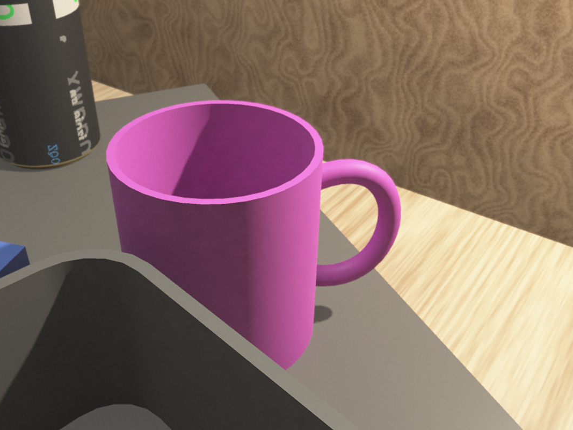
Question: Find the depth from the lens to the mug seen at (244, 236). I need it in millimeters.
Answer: 216 millimeters

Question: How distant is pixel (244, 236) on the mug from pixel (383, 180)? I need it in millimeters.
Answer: 70 millimeters

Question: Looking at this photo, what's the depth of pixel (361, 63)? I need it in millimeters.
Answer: 654 millimeters

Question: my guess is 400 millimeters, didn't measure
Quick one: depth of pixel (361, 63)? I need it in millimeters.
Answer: 654 millimeters

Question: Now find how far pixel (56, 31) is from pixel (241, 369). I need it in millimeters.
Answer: 261 millimeters

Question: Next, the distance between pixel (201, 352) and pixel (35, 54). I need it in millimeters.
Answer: 241 millimeters

